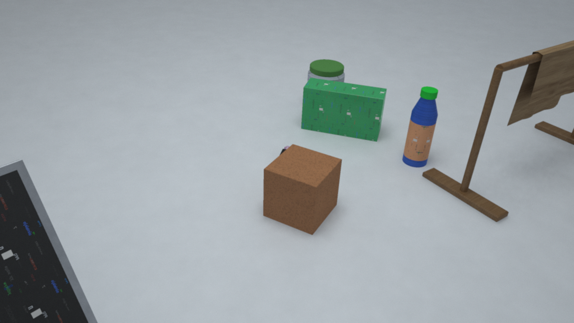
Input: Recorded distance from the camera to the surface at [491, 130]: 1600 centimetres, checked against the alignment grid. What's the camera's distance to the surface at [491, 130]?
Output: I think there's been a mix-up: it looks like 104.5 centimetres, not 1600 centimetres.
